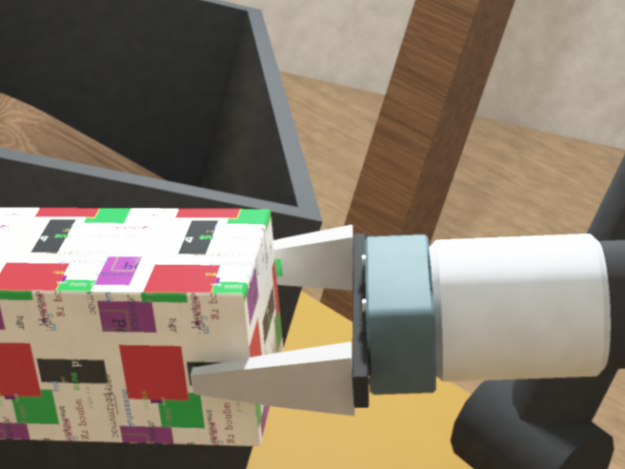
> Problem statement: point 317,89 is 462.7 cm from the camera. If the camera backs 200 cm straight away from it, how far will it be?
That comes to 662.7 cm.
